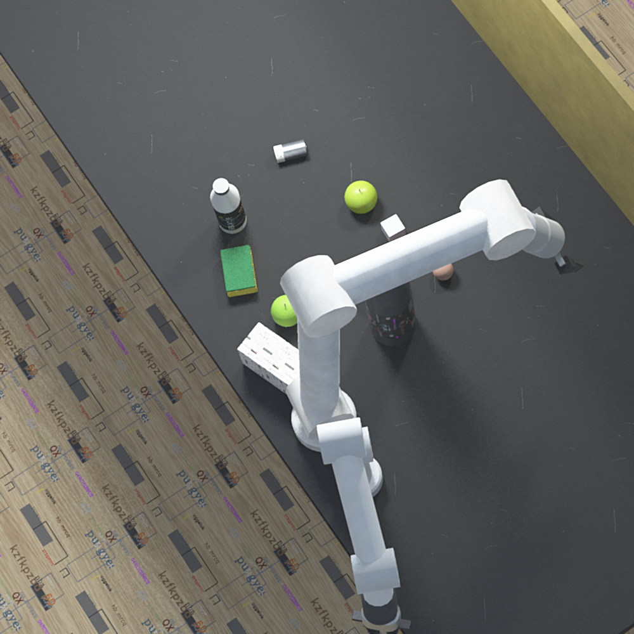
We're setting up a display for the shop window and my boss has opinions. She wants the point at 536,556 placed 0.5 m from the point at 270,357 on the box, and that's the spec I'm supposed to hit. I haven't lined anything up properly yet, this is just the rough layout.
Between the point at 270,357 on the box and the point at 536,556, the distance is 0.6 m.
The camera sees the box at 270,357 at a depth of 4 m.
